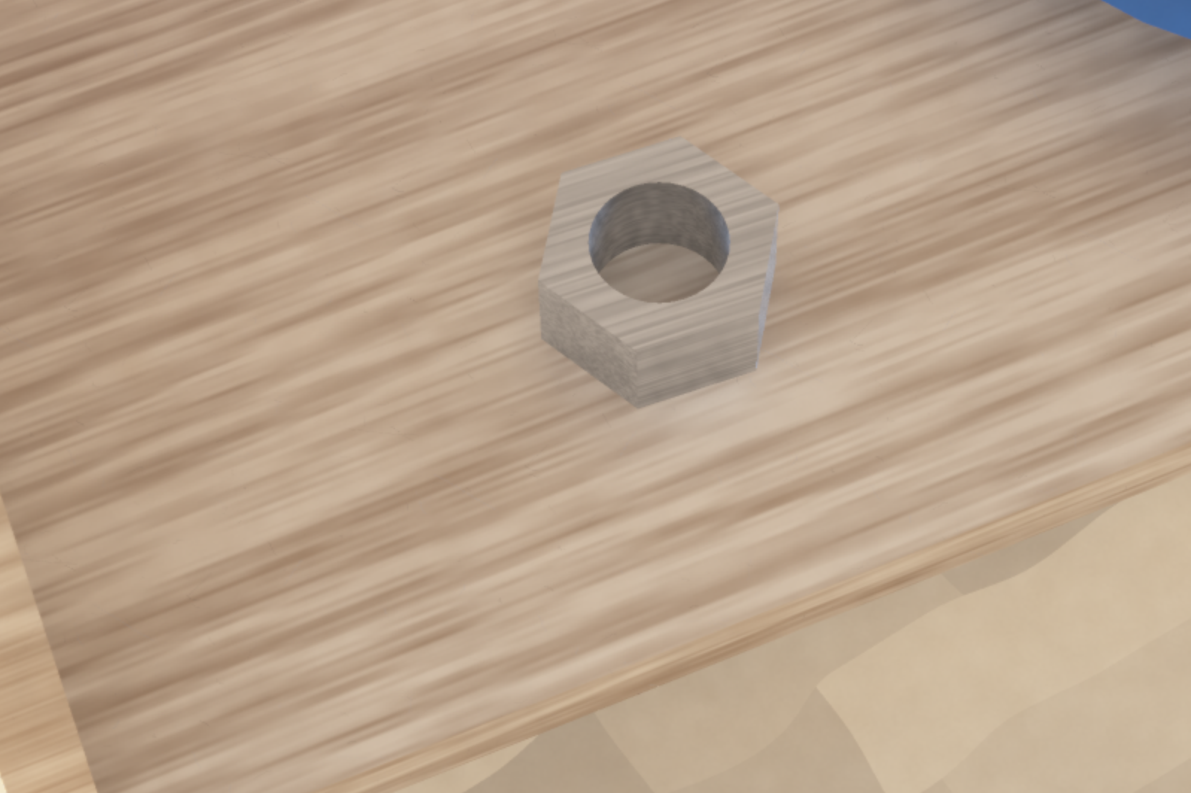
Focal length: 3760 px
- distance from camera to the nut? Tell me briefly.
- Roughly 554mm from the viewpoint.
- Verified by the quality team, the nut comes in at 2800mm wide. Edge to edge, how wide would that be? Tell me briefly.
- I think there's been a mix-up: it looks like 33mm, not 2800mm.
